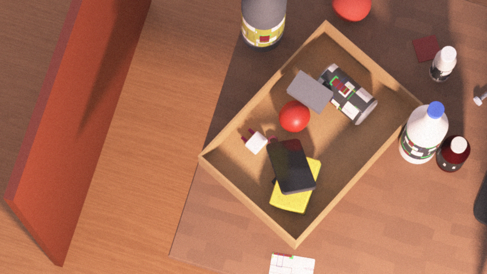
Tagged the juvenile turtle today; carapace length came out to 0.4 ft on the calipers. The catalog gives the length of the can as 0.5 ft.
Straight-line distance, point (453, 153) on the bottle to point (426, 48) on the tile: 1.1 ft.
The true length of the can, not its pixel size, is 0.5 ft.
